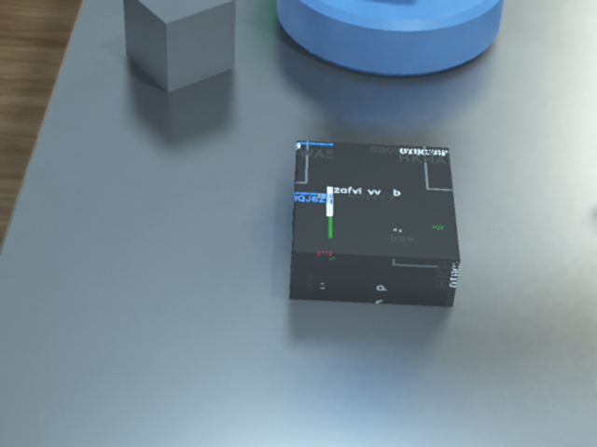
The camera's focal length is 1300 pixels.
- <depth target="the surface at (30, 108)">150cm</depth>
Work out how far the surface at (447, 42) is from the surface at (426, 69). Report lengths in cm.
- 1.5 cm
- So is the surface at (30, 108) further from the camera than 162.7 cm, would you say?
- no
